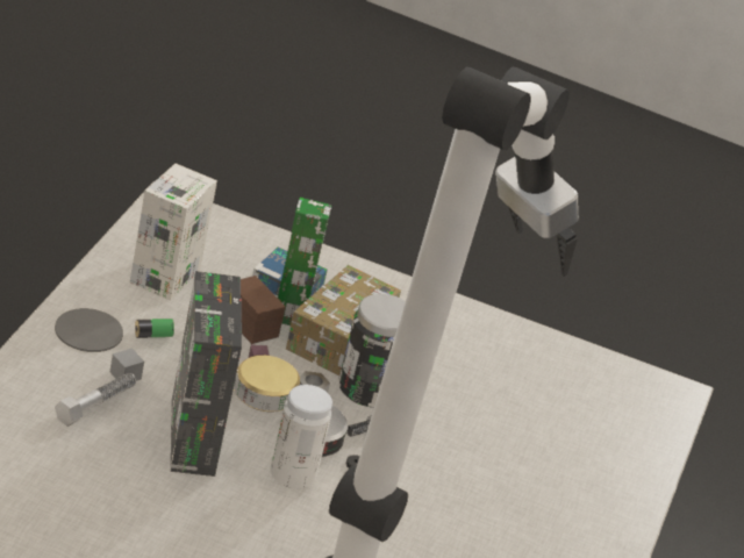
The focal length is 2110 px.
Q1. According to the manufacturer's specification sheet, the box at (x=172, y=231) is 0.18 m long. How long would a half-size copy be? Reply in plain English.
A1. That would be 0.09 m.

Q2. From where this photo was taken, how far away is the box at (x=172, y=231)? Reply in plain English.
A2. The depth is 2.85 m.

